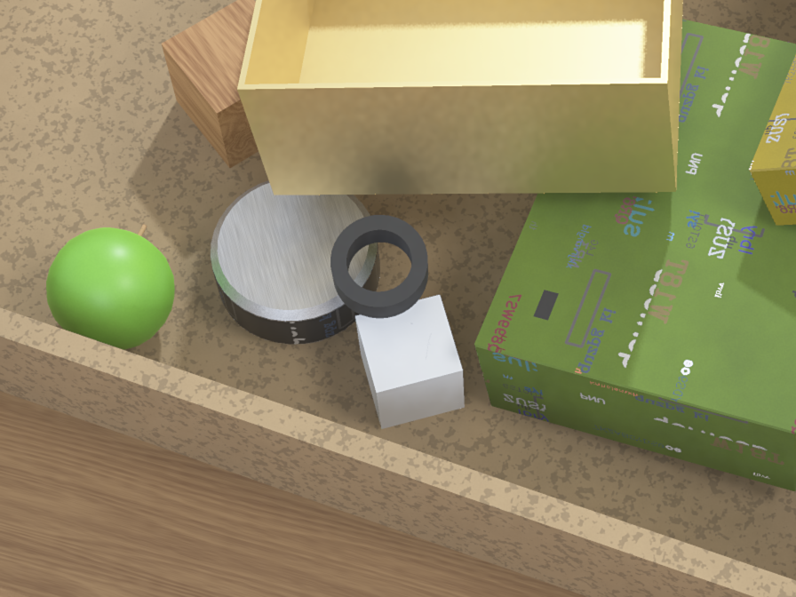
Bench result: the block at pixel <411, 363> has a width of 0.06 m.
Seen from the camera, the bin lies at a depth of 1.39 m.
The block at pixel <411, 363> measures 0.06 m across.
